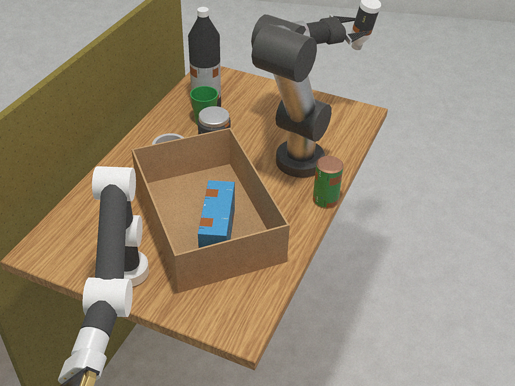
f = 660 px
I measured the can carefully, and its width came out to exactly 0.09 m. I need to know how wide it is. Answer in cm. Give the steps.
True span = 9.0 cm (as stated)
No estimate is needed, so the answer is 9.0 cm.
